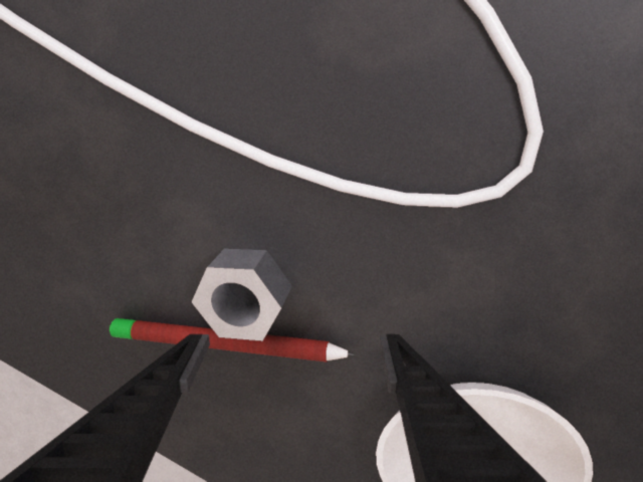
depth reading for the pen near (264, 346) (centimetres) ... 23.2
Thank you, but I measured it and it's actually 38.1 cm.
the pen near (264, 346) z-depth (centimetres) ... 38.1
